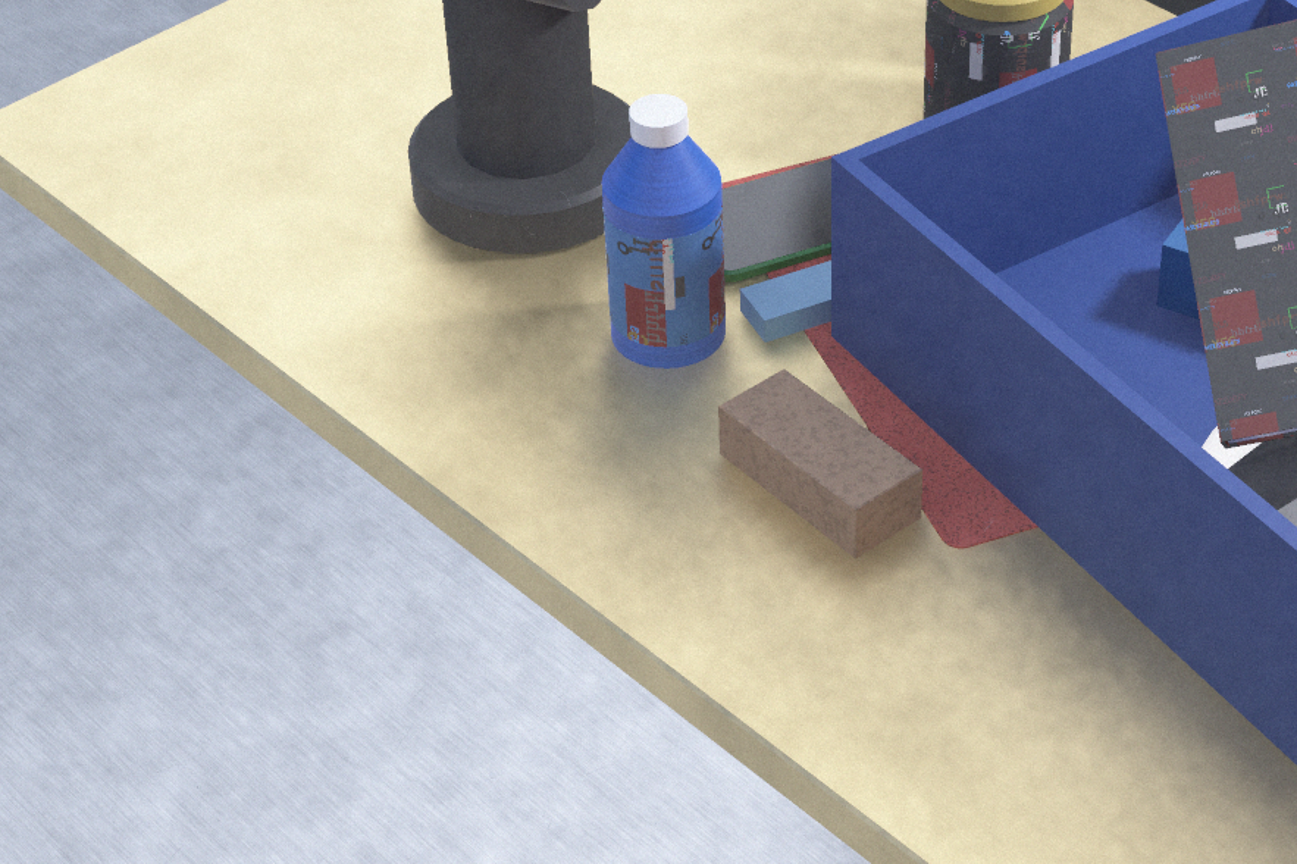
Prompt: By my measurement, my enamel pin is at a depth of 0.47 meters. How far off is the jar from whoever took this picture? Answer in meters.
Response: Roughly 1.57 meters from the viewpoint.

